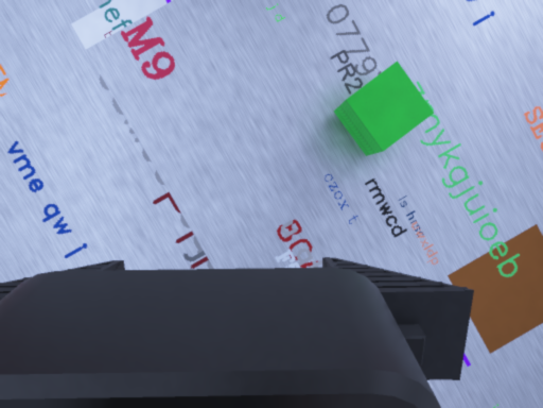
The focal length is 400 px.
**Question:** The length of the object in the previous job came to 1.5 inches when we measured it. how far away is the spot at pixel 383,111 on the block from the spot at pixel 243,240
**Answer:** 5.5 inches

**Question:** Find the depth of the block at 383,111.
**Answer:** 10.6 inches

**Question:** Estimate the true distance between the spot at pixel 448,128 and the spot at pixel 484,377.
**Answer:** 8 inches

